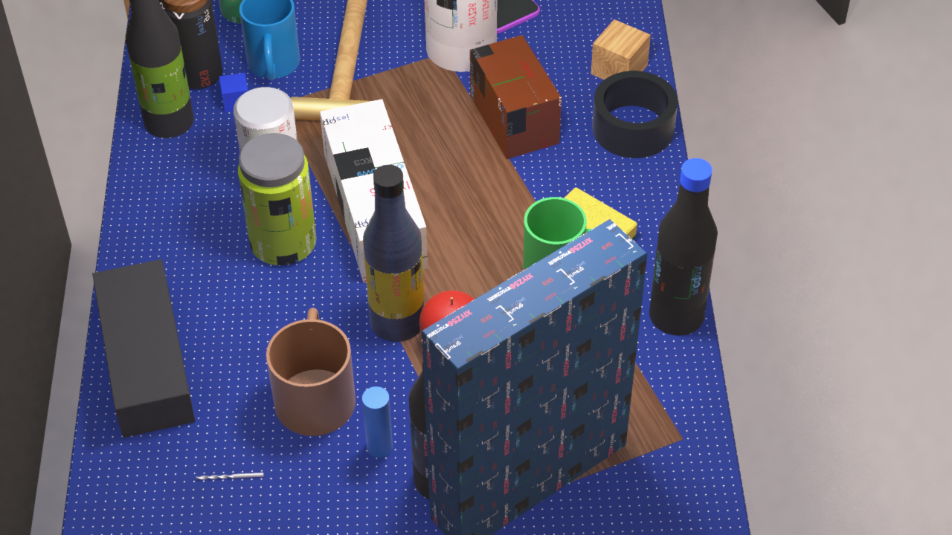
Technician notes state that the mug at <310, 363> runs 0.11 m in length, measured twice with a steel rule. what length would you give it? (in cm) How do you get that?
Real size = 11.0 cm (from the question)
No estimate is needed, so the answer is 11.0 cm.
